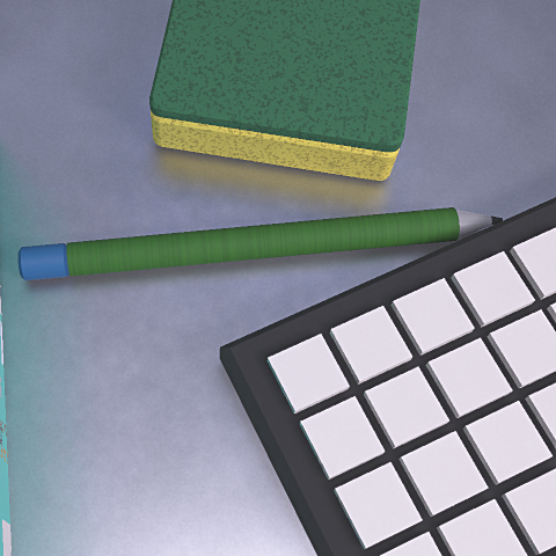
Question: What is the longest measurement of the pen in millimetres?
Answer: Around 141 mm

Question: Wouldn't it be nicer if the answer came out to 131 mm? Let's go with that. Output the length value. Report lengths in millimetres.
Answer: Around 141 mm

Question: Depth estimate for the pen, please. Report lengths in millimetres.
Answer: Around 272 mm

